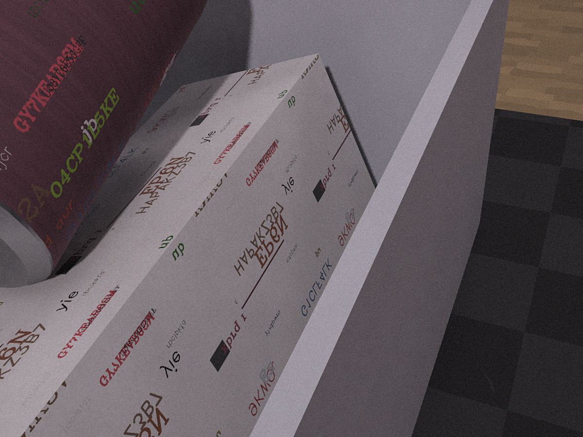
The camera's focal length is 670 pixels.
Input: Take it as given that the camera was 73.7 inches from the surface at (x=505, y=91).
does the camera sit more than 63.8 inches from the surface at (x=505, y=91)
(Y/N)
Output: Y
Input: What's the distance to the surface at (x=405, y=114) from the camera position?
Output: 13.2 inches
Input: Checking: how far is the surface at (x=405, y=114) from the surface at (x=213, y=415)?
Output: 7.2 inches
